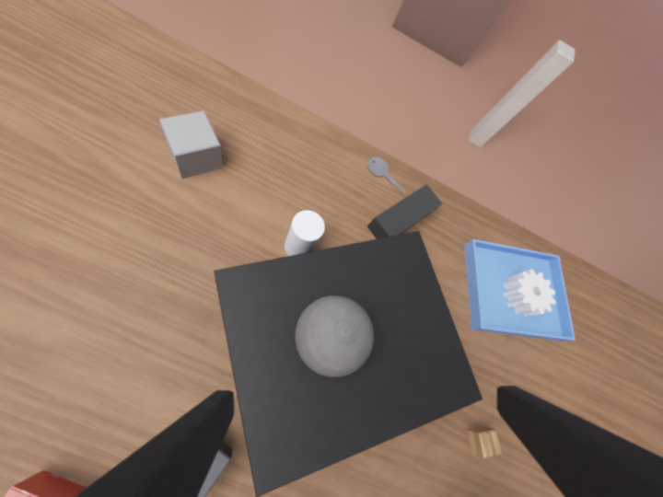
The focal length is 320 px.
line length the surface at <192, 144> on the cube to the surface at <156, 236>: 4 in
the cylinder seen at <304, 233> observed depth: 11 in
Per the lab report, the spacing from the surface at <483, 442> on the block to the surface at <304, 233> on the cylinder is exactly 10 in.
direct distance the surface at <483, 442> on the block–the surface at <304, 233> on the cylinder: 10 in
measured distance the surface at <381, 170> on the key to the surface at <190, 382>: 12 in
